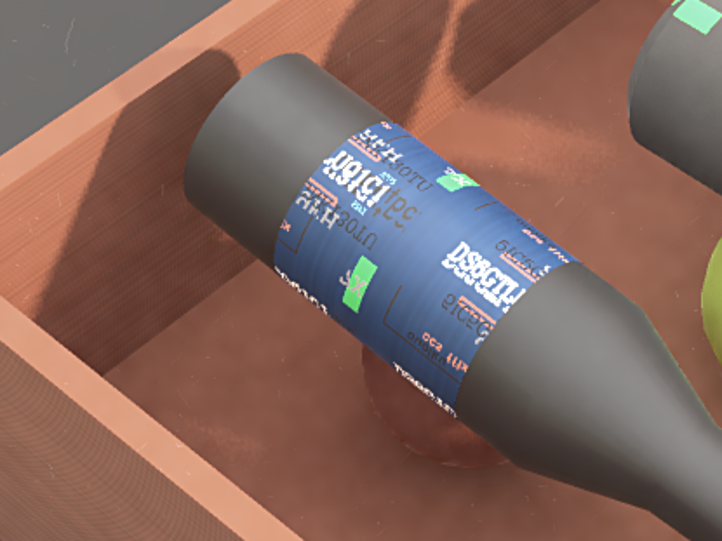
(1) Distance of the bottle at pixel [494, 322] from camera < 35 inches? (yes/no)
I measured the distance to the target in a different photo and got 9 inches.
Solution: yes
